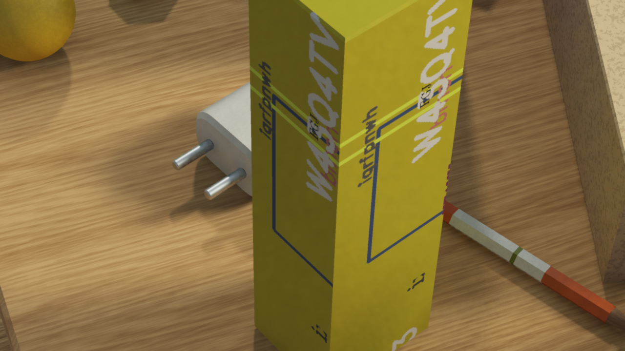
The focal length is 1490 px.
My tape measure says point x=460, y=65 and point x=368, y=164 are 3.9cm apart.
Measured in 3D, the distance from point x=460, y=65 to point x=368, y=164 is 3.9cm.
